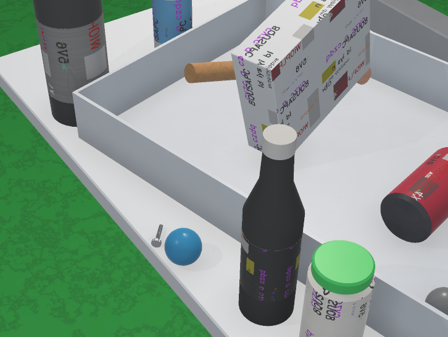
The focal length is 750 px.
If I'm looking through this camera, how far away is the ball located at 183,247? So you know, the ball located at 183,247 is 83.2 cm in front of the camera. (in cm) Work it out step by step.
Depth = 83.2 cm, as given
So the depth is 83.2 cm.
